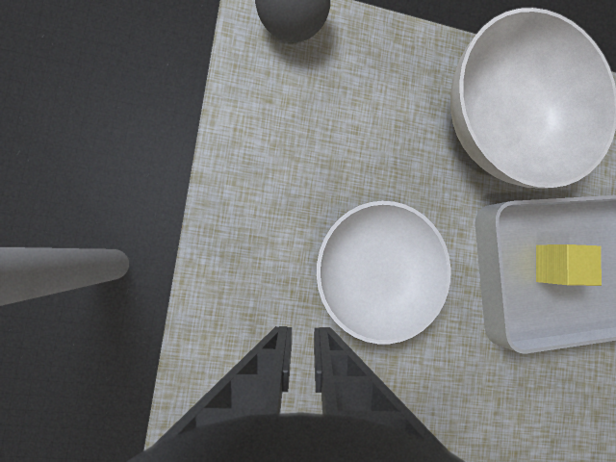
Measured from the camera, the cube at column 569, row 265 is 0.3 metres away.
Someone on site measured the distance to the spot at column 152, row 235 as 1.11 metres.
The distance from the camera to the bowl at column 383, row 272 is 0.3 metres.
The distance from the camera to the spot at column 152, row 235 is 1.11 metres.
